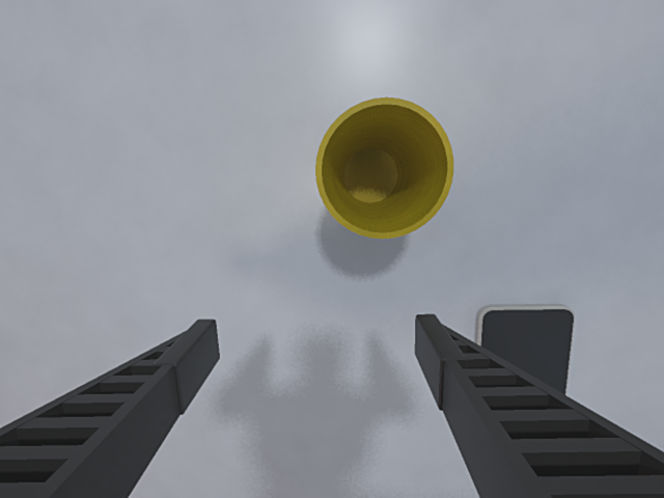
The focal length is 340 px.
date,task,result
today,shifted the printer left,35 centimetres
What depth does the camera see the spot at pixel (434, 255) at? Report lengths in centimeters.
27 centimetres

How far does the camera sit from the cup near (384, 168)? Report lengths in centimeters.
25 centimetres

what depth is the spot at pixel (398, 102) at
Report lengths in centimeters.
15 centimetres

